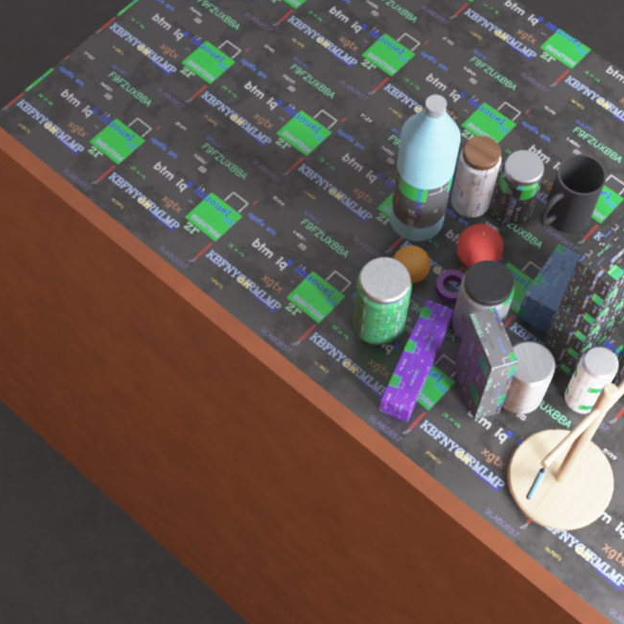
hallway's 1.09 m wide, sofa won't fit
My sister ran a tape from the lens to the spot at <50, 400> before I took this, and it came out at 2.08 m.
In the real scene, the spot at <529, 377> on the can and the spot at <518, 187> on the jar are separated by 0.29 m, point to point.
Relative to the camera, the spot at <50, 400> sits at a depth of 2.08 m.
